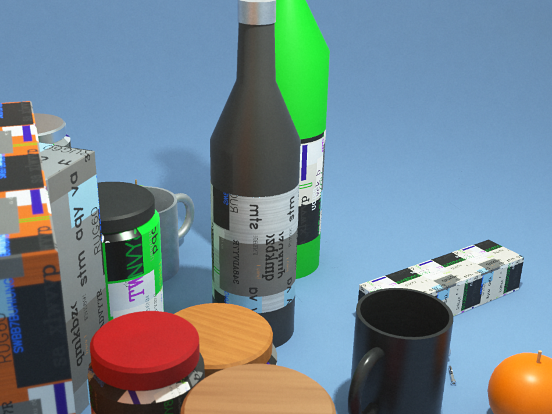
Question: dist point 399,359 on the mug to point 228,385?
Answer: approximately 190 mm

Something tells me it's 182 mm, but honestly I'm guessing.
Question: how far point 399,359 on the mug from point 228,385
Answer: approximately 190 mm

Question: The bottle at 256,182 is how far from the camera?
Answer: approximately 609 mm

